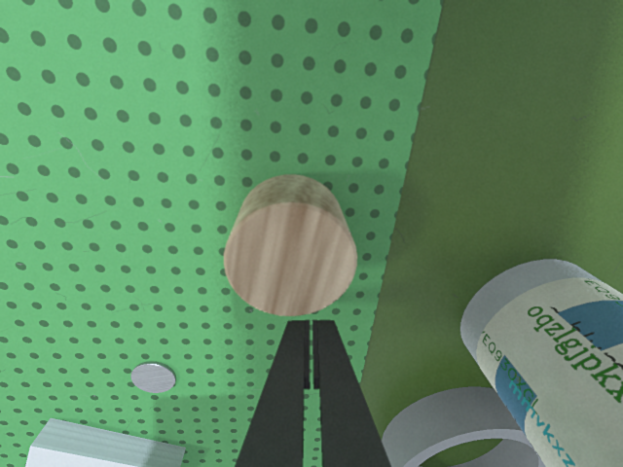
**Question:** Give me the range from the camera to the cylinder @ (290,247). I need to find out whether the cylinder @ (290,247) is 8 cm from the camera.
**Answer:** 9 cm.

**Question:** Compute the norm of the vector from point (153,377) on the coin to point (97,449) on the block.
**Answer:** 6 cm.

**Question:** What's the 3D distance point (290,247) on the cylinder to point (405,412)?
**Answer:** 15 cm.

